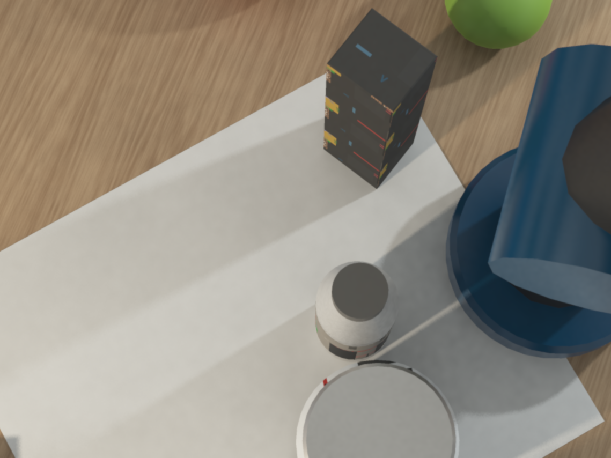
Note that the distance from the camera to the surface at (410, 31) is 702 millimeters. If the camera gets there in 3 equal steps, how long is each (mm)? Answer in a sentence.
Going by the figure you gave, it's 234 millimeters.
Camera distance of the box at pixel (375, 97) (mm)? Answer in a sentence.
That's 556 millimeters.
